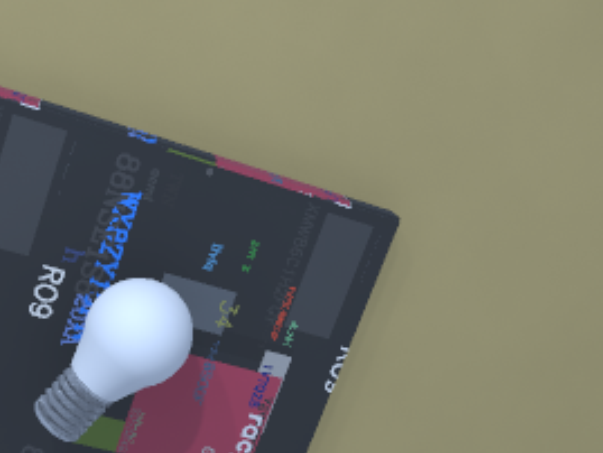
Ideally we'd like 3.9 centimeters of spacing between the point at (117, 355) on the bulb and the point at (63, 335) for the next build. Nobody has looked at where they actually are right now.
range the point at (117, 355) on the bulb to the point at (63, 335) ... 3.4 centimeters
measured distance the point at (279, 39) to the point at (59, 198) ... 7.9 centimeters
